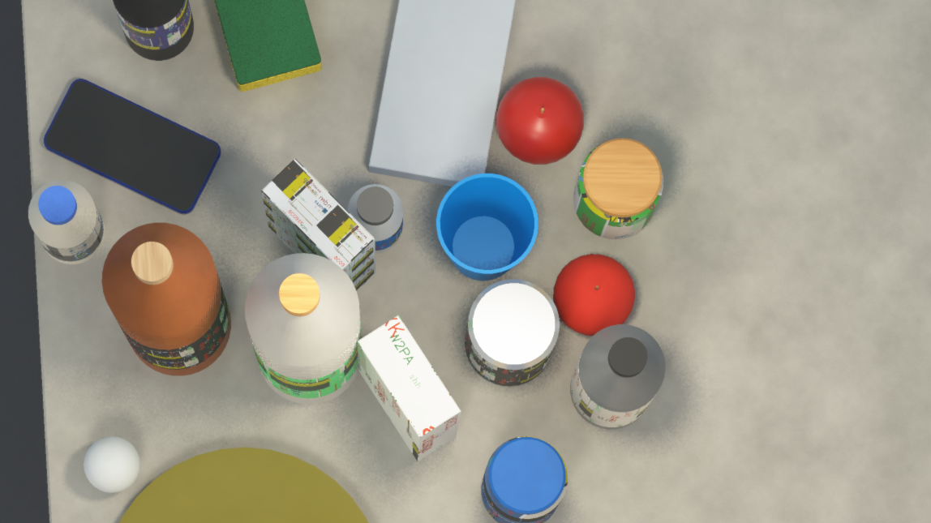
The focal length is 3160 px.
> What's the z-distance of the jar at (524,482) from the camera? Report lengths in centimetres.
250 cm.
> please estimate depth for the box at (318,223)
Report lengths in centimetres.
250 cm.
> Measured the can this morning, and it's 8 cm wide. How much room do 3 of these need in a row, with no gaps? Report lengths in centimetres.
24 cm.
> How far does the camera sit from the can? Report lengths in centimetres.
278 cm.
